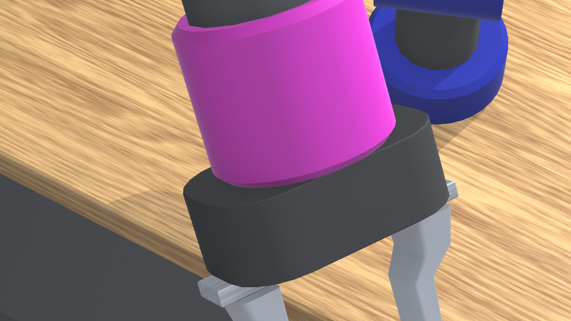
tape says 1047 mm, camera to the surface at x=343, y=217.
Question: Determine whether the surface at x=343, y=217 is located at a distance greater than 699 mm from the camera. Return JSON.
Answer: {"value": true}

